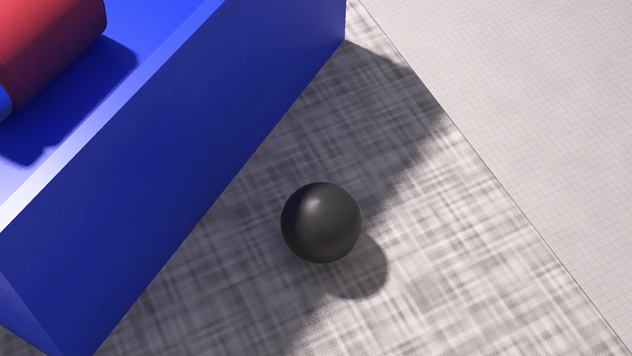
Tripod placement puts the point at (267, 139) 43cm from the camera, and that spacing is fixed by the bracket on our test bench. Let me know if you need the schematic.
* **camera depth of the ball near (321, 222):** 35.2cm.
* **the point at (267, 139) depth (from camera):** 43cm.
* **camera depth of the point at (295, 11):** 39.3cm.
